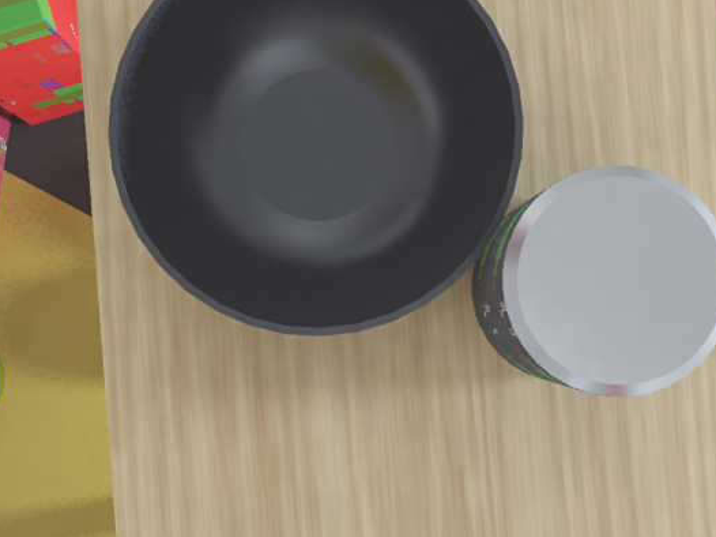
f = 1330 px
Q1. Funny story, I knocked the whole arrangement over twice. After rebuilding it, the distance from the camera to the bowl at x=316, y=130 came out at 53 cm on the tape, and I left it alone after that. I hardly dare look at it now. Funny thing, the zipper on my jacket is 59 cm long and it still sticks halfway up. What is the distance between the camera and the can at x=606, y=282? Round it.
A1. 42 cm.

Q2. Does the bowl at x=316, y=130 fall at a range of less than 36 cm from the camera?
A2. No.

